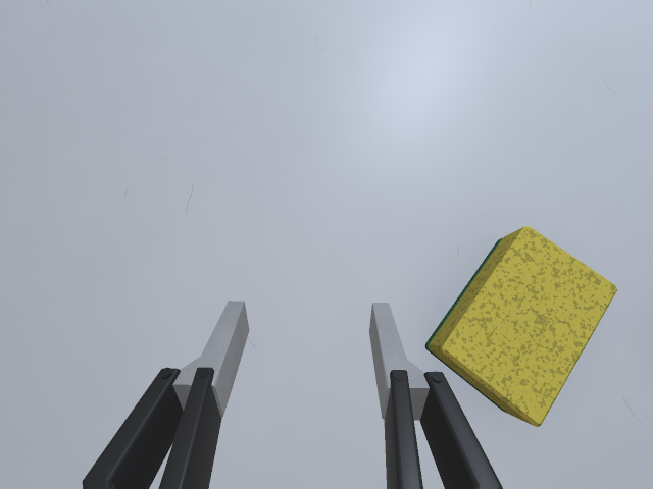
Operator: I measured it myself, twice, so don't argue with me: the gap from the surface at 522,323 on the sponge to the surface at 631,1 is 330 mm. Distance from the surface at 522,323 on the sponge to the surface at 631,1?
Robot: 330 mm
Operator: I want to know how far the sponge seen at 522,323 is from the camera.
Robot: around 175 mm
